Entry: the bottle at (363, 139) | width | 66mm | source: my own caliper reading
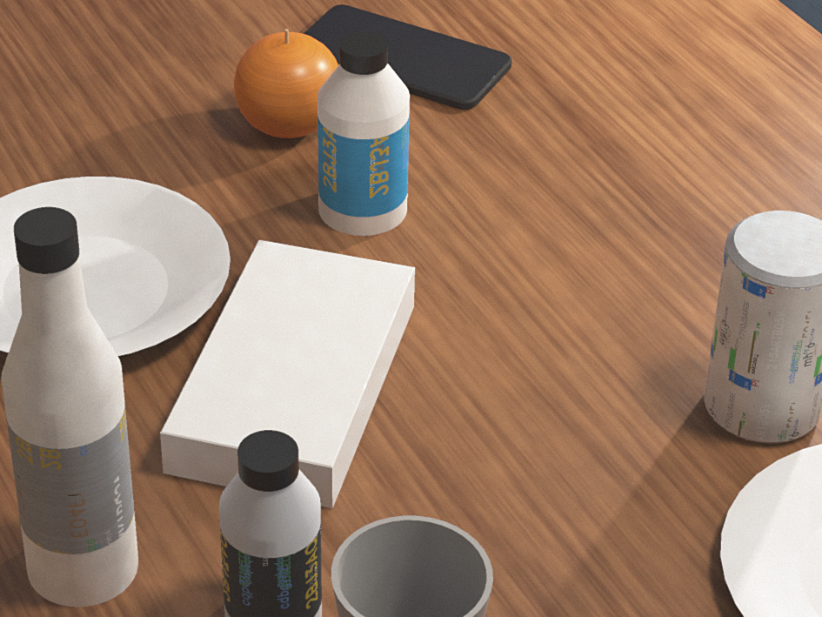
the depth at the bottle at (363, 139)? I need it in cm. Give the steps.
Real span = 6.6 cm, as given
Endpoints: (317, 133), (408, 133)
Span in the image = 408 - 317 = 91 px
Focal length ~ 2130 px
Depth = focal length * real span / span in the image = 2130 * 6.6 / 91 = 154.5 cm
